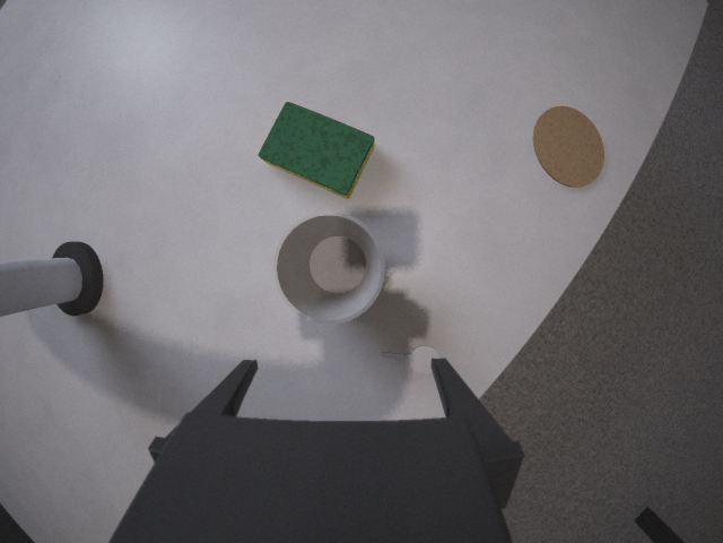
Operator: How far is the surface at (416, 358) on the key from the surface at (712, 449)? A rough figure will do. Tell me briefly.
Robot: ~2.1 m
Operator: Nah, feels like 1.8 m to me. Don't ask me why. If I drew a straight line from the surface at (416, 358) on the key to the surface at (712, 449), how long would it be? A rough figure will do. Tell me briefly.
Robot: Roughly 2.1 m in a straight line.
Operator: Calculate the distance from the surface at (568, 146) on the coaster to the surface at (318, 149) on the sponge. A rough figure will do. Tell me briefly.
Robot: It comes to 0.26 m.
